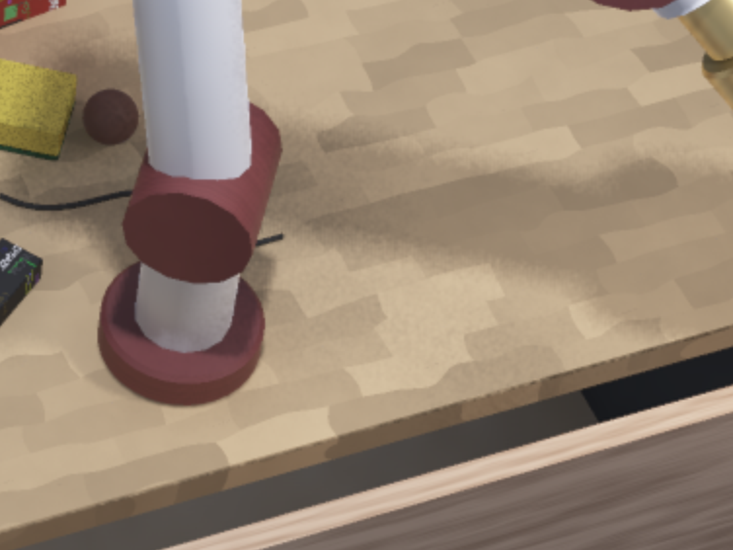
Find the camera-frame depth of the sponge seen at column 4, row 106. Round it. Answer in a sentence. The camera is separated from the sponge seen at column 4, row 106 by 255cm.
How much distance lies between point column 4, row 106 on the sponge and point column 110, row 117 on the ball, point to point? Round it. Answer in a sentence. The 3D distance between point column 4, row 106 on the sponge and point column 110, row 117 on the ball comes to 8cm.
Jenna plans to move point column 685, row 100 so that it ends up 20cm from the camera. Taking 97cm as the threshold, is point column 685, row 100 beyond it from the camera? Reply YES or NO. YES.
